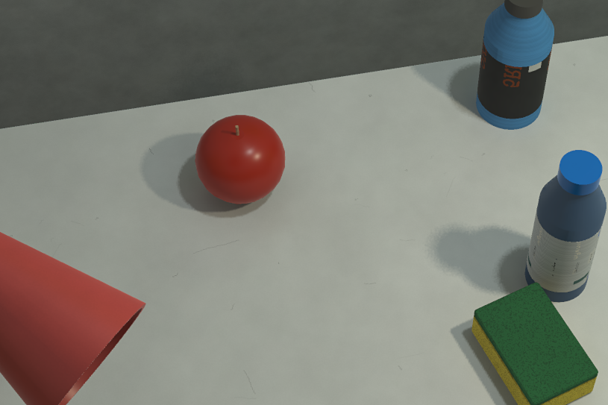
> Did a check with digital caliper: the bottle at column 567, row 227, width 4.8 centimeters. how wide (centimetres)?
4.8 centimeters
